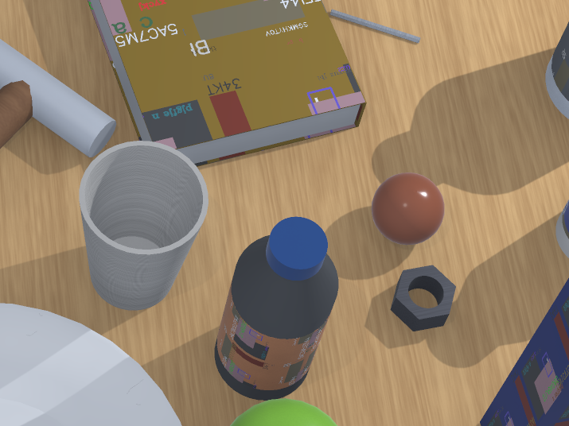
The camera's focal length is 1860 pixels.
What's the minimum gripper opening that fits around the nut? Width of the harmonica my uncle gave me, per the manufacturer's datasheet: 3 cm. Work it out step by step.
Depth ≈ 107.3 cm
Endpoints: (395, 291), (450, 305)
Apparent size = sqrt((450 - 395)^2 + (305 - 291)^2) = 57 px
True size = depth * apparent size / focal length = 107.3 * 57 / 1860 = 3.3 cm
